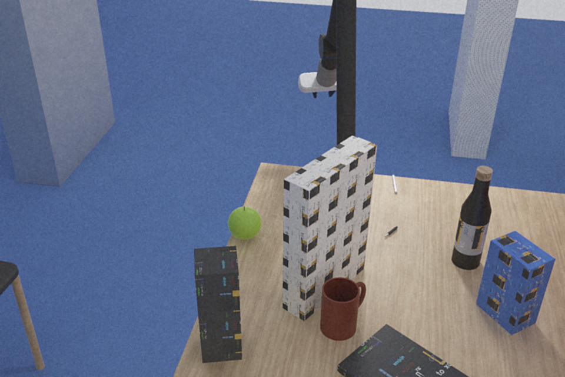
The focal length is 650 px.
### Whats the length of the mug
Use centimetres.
The longest visible dimension of the mug is 11.6 cm.

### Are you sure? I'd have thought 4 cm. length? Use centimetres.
The span of the mug along its longest direction is 11.6 cm.

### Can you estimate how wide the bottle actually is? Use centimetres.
The bottle measures 5.8 cm across.

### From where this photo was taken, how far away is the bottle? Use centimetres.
Seen from the camera, the bottle lies at a depth of 130.6 cm.

